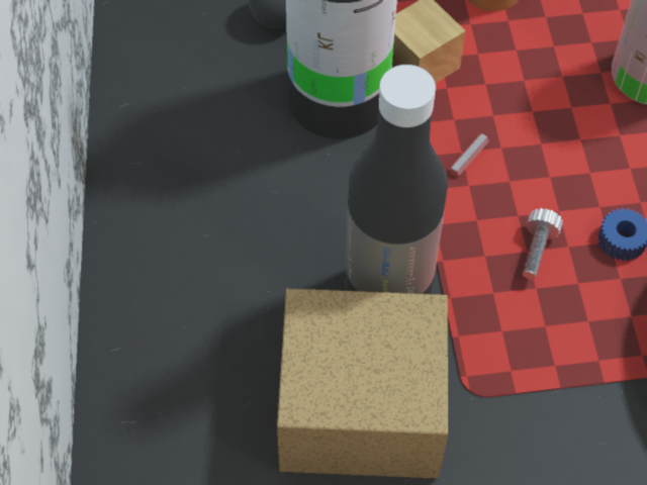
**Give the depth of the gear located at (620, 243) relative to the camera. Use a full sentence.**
The gear located at (620, 243) has a depth from the camera of 92.6 centimetres.

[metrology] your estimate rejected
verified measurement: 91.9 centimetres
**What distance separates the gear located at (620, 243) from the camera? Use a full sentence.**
The camera sees the gear located at (620, 243) at a depth of 91.9 centimetres.

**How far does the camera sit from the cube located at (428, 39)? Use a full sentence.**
Along the camera's viewing axis, the cube located at (428, 39) is 97.6 centimetres out.

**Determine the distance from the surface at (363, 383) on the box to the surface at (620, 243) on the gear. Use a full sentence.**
The straight-line distance between the surface at (363, 383) on the box and the surface at (620, 243) on the gear is 23.1 centimetres.

